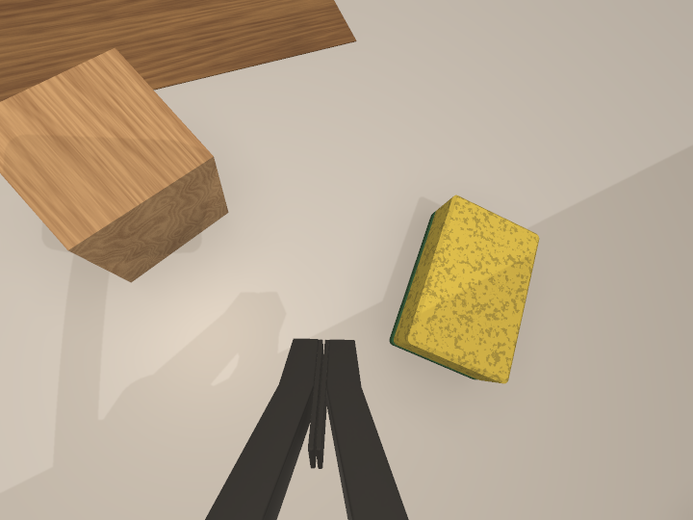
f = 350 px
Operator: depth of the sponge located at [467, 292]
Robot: 0.183 m.
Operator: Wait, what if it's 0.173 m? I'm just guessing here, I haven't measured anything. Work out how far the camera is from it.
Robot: 0.183 m.
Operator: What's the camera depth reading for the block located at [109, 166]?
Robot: 0.13 m.
